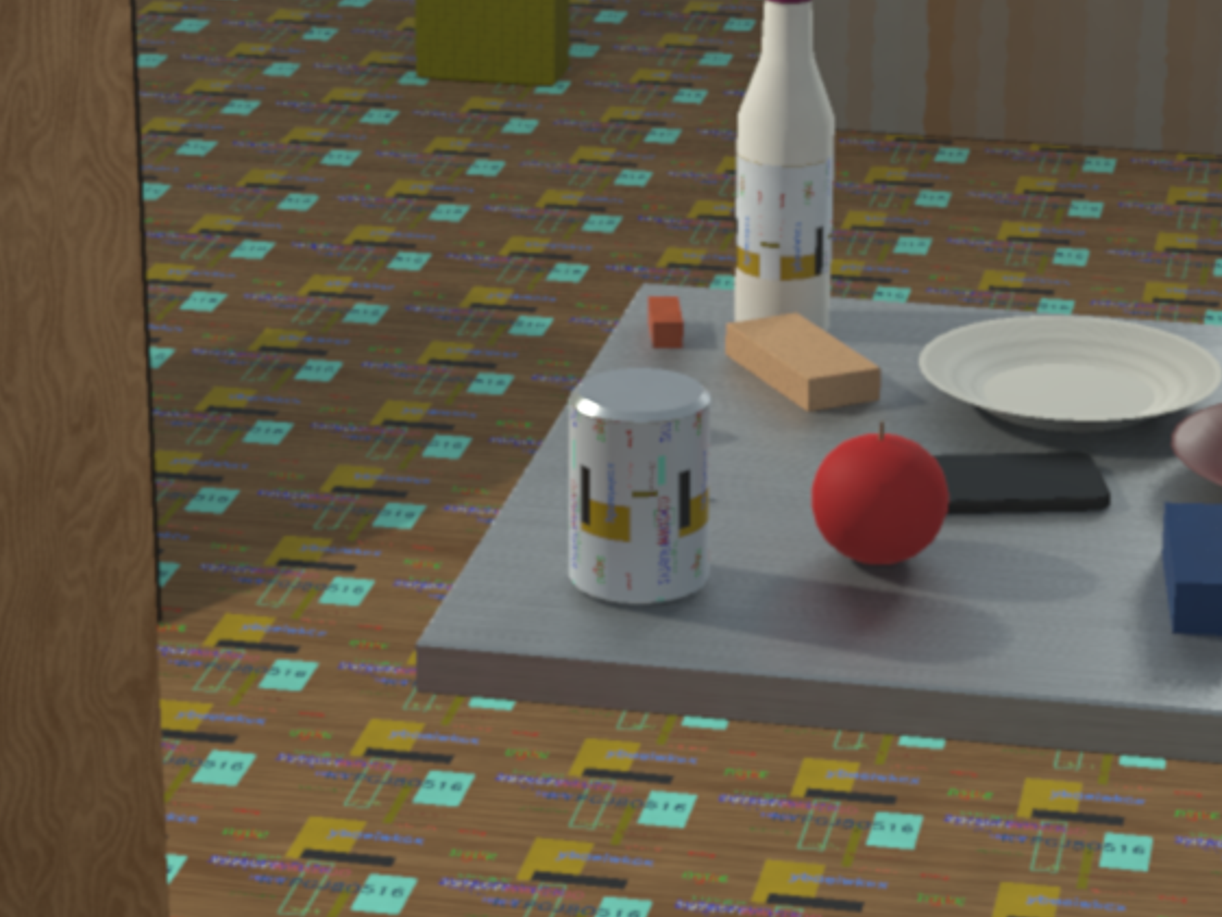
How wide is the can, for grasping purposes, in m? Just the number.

0.07

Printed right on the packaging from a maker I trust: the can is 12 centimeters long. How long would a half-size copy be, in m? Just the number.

0.06

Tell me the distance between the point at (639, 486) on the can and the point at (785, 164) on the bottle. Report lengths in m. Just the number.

0.42

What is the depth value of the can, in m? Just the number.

1.89

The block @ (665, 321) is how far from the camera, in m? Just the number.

2.28

